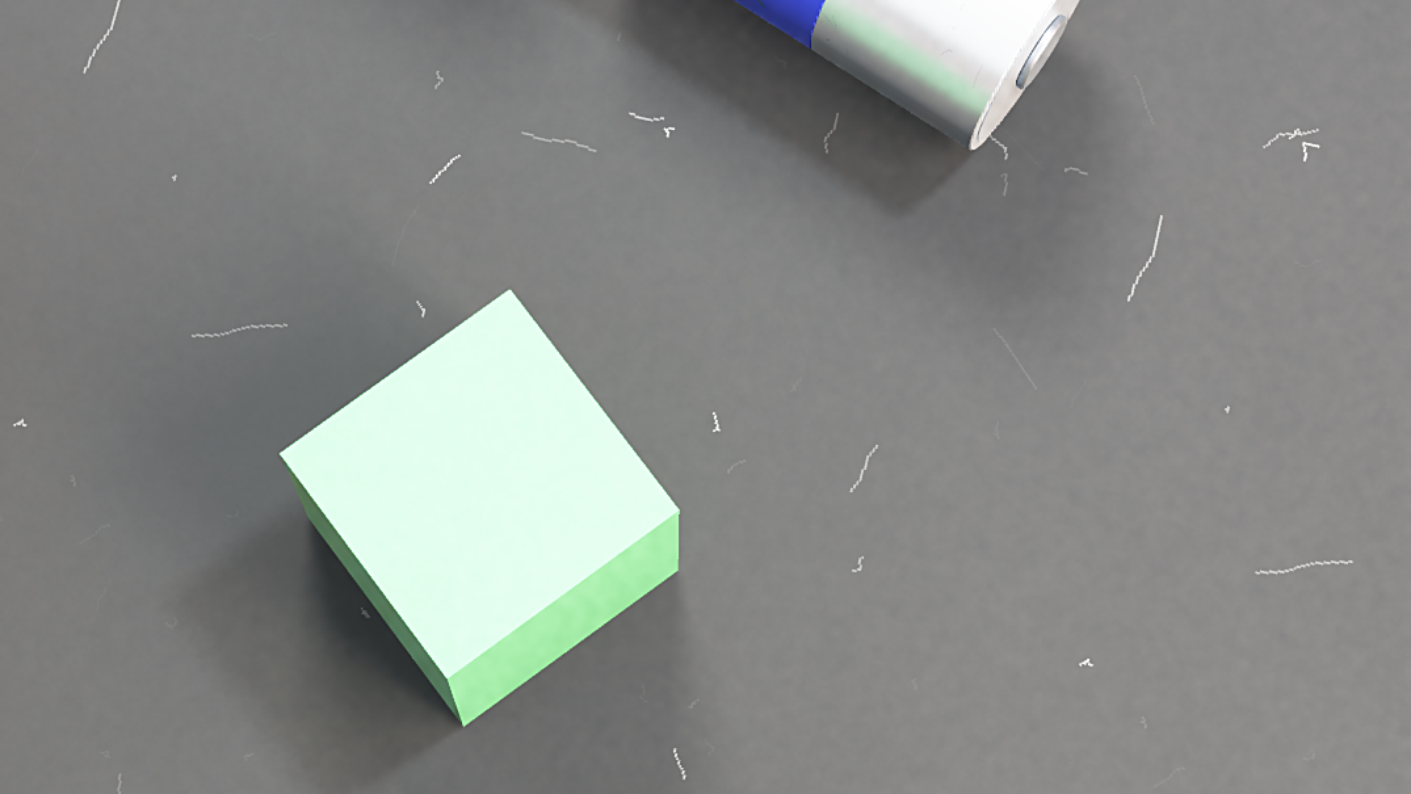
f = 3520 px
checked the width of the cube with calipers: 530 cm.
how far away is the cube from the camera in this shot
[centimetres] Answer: 45.3 cm
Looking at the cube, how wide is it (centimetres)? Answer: I think there's been a mix-up: it looks like 4 cm, not 530 cm.
